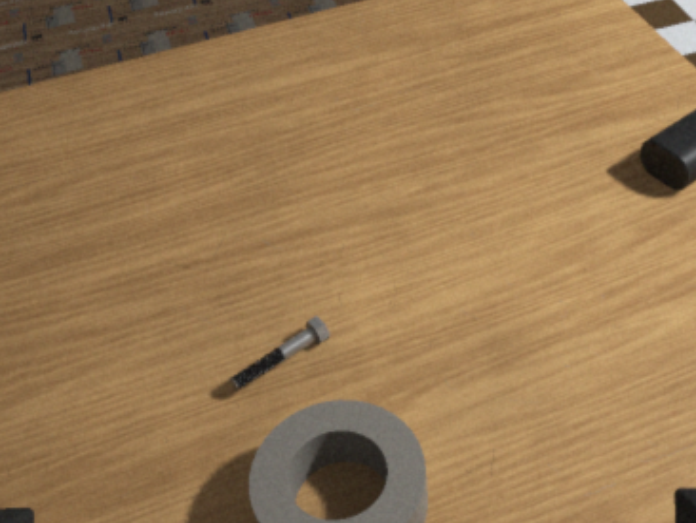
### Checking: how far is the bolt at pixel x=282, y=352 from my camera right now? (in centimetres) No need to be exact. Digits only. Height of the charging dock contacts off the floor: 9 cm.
36

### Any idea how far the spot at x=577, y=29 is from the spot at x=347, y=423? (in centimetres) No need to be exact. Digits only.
28

